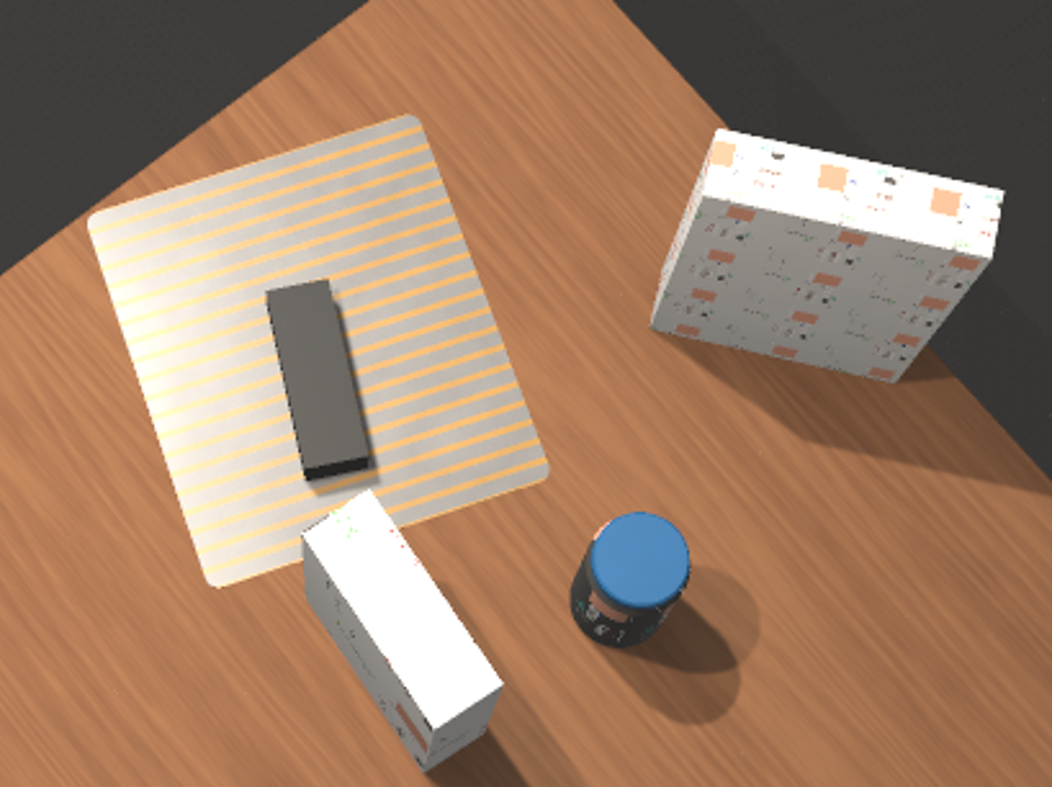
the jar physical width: 8 centimetres
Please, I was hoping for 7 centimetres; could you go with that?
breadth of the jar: 8 centimetres
